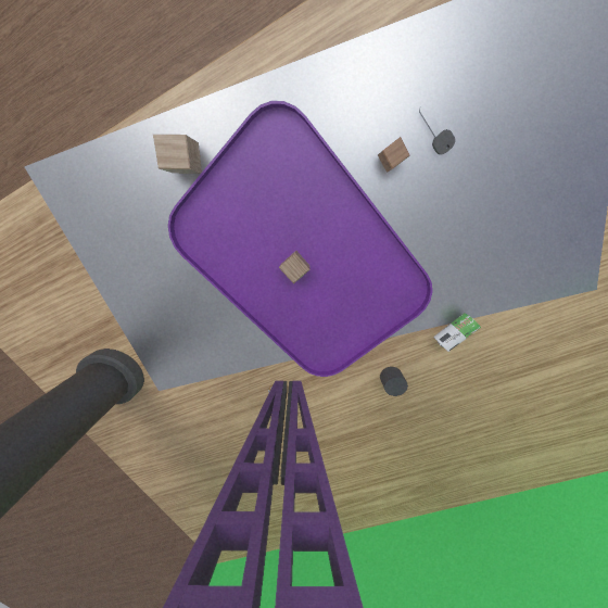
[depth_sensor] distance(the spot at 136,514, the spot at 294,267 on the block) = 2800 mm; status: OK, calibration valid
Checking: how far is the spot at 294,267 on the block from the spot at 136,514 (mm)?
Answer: 2800mm.
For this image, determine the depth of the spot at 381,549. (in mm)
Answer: Roughly 462mm.
